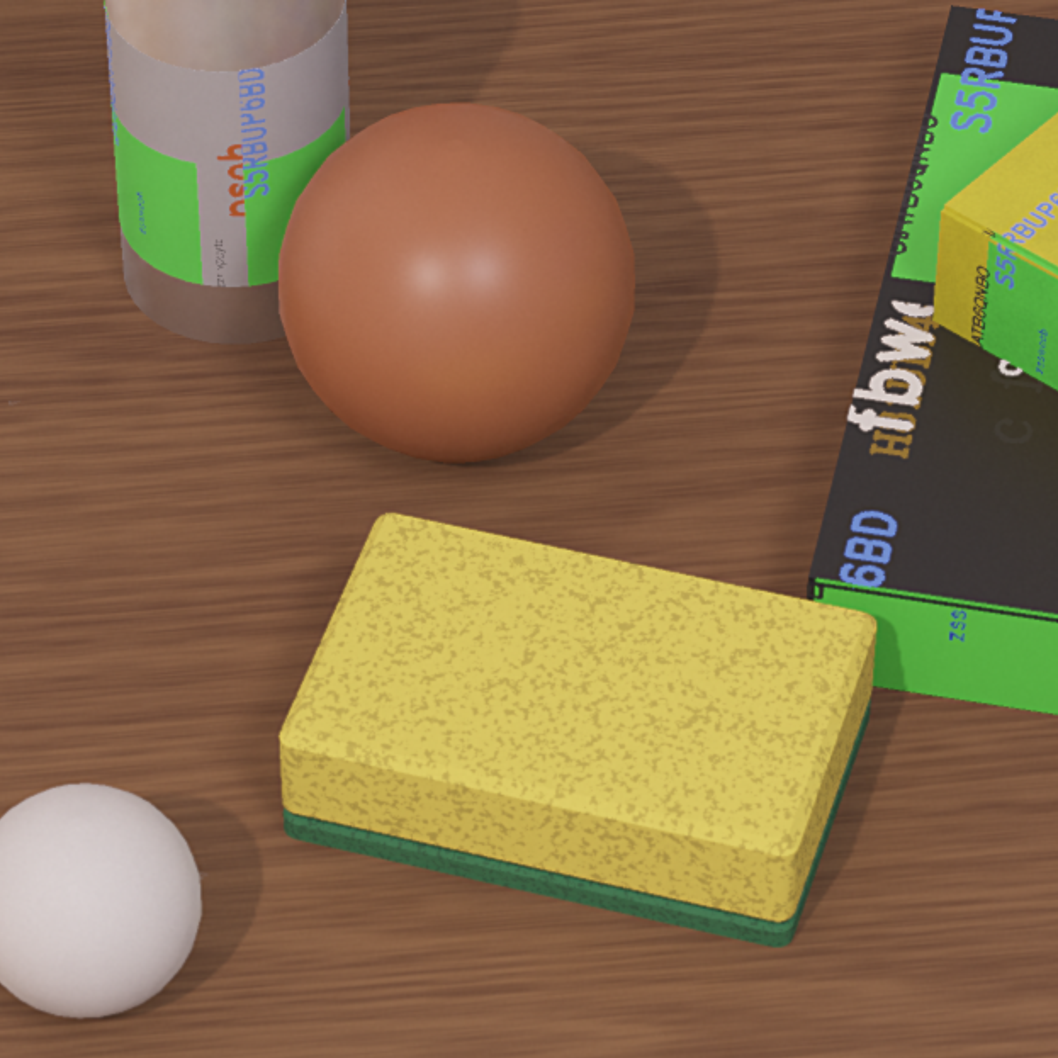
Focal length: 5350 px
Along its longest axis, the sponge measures 96 millimeters.
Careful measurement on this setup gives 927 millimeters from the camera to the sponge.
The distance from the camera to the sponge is 927 millimeters.
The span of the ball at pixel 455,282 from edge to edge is 65 millimeters.
